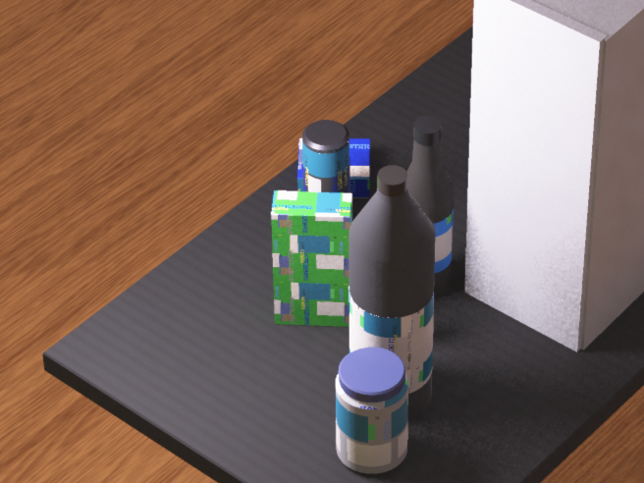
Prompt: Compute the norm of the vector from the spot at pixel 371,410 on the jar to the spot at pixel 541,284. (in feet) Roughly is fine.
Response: 1

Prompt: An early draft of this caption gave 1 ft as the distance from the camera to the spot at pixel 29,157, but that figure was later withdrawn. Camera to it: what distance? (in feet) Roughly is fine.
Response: 15

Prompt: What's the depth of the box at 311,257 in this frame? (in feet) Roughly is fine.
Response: 10

